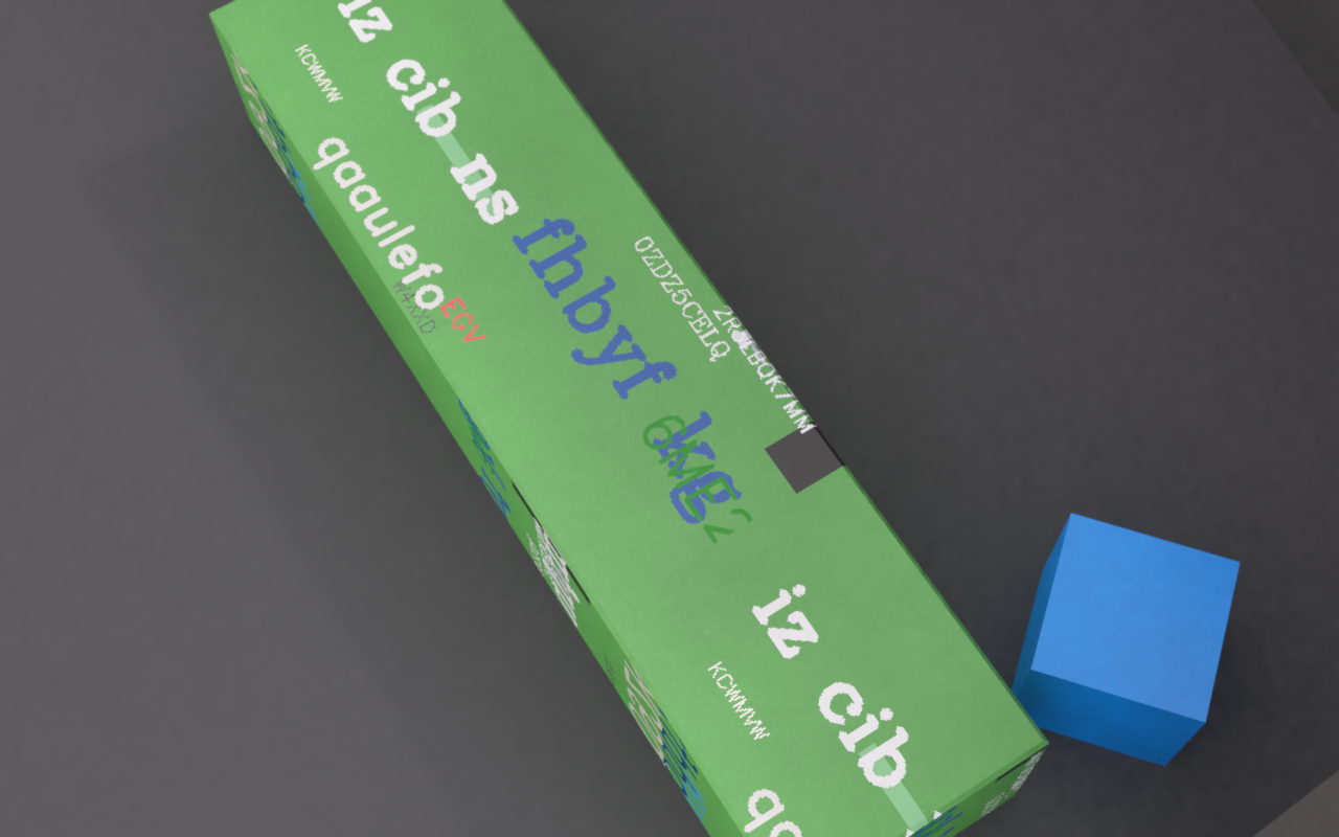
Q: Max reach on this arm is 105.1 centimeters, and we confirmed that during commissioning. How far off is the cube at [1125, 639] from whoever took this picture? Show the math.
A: Real size ≈ 3.1 cm
Endpoints: (1032, 614), (1216, 668)
Size in the image = √((1216 − 1032)² + (668 − 614)²) = 192 px
Focal length ≈ 1880 px
Depth = focal length × real size ÷ size in the image = 1880 × 3.1 ÷ 192 = 30.4 cm
